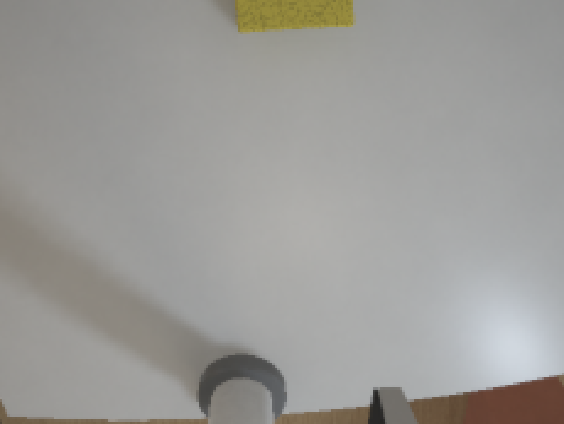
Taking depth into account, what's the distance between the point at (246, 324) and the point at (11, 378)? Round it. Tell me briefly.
About 0.28 m apart.

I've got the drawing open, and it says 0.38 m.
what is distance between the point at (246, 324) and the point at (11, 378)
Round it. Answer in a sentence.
No need to estimate: it's 0.38 m.

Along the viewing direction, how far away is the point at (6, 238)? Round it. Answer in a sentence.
That's 0.61 m.

